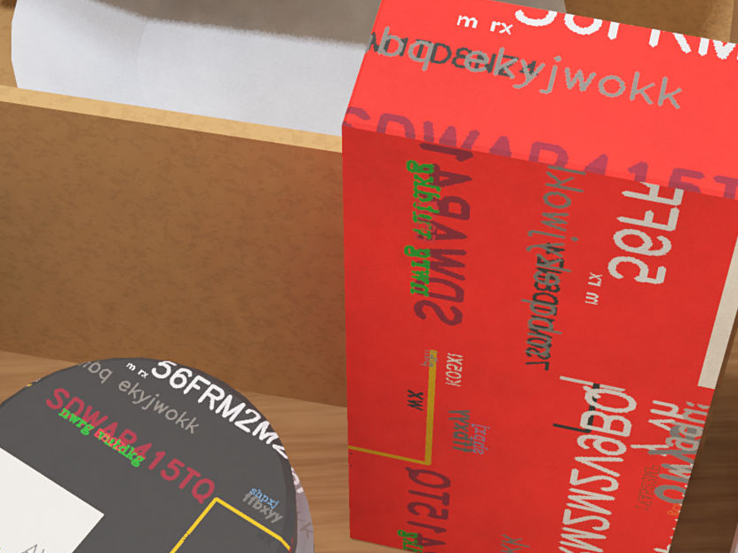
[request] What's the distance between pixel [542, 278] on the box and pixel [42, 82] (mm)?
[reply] 243
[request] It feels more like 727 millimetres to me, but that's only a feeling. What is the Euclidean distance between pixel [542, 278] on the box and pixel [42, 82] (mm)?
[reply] 243
